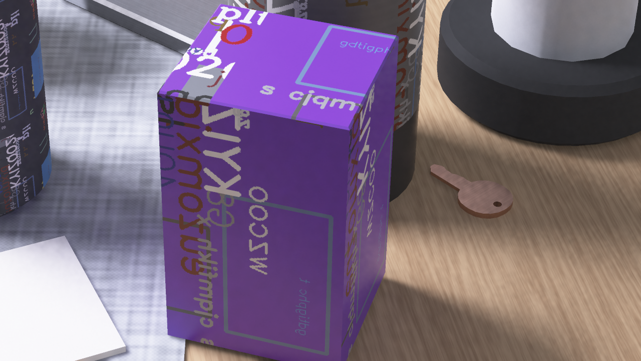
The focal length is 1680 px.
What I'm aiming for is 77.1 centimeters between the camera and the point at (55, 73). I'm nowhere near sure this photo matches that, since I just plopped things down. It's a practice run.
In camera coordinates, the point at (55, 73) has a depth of 85.4 centimeters.
